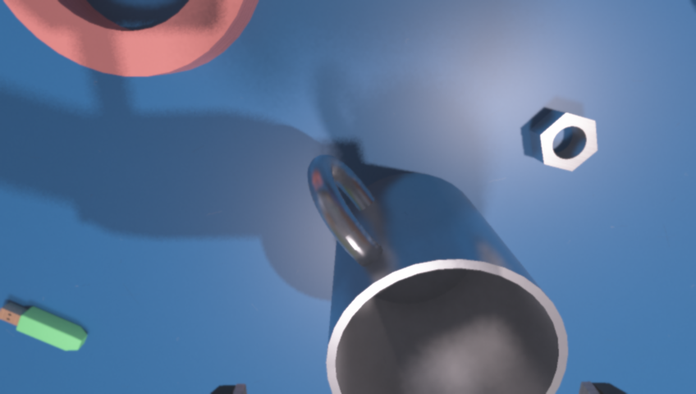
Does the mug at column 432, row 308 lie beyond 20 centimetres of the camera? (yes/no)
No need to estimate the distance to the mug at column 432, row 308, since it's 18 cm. no
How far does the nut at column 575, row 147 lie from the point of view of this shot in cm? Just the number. 15.9
